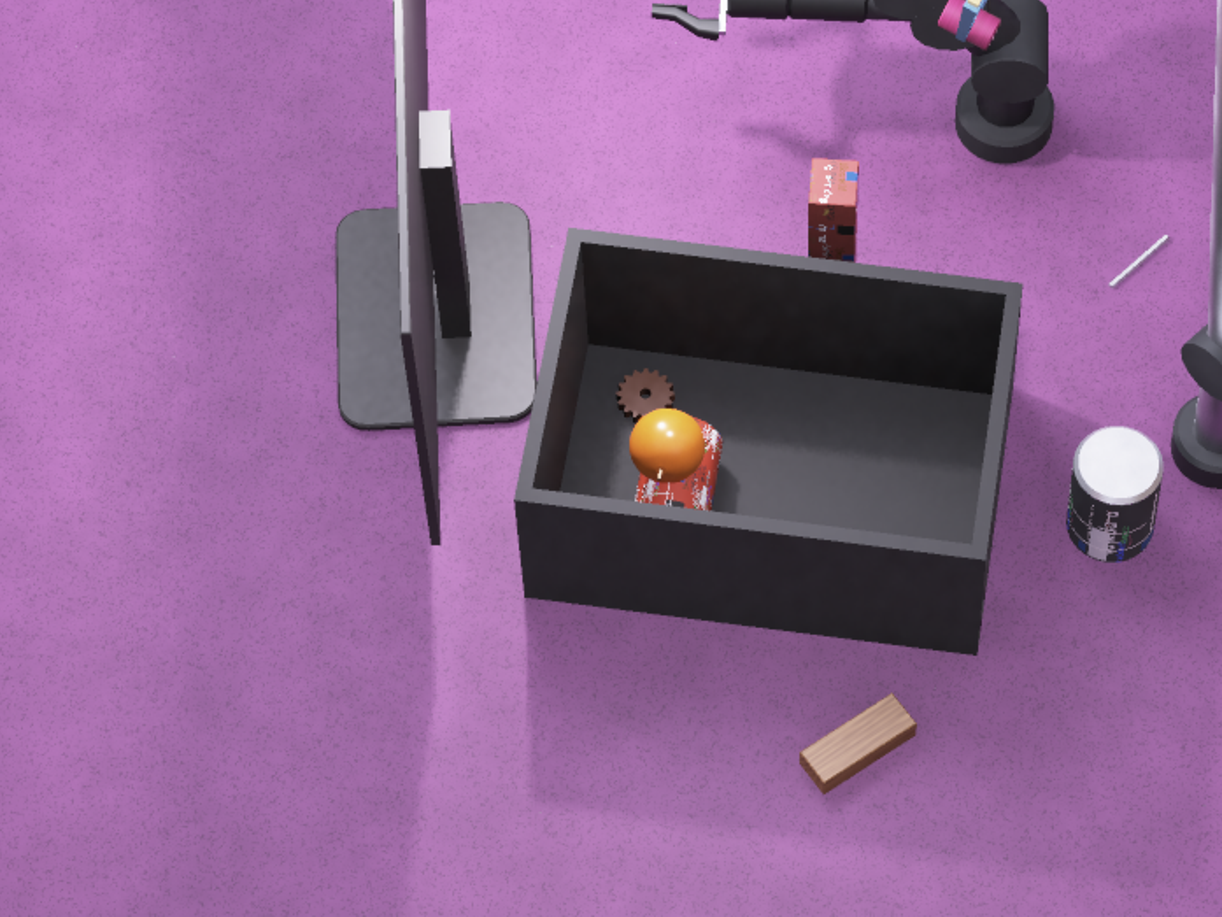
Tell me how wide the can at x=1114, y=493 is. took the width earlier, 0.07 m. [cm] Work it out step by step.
Real size ≈ 7.0 cm, as given
There's nothing to calculate: the width is 7.0 cm.
